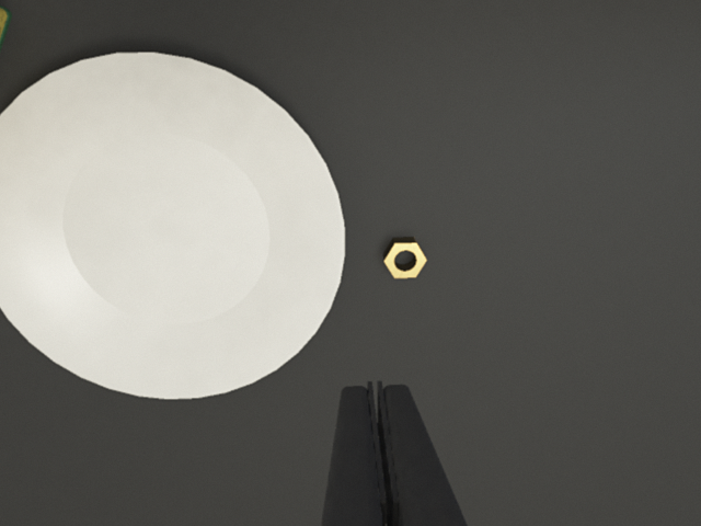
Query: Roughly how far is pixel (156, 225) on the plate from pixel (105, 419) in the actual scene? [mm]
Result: 171mm
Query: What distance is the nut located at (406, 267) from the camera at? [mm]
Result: 459mm
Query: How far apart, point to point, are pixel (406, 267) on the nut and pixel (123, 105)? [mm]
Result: 216mm
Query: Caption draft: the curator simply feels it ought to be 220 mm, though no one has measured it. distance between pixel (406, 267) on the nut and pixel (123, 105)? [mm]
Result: 216mm
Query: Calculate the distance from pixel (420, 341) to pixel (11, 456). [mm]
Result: 337mm
